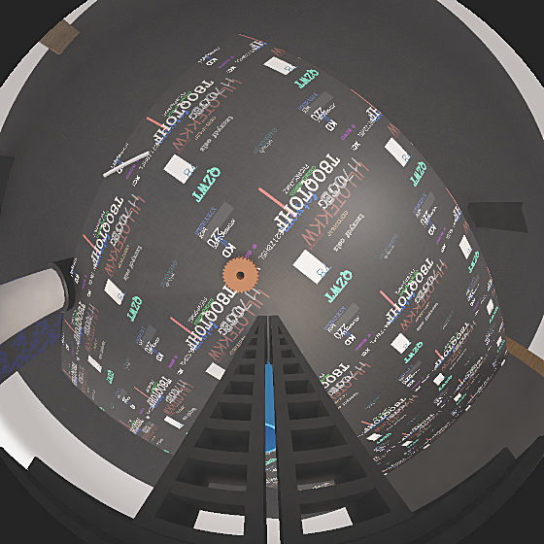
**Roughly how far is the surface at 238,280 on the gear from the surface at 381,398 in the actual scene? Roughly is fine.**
Around 0.32 m

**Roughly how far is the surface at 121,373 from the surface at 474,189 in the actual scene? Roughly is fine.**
Around 1.83 m

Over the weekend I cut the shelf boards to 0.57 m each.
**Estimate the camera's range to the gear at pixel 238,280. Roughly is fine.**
Around 0.22 m

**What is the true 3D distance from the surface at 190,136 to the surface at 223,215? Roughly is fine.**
Around 0.11 m

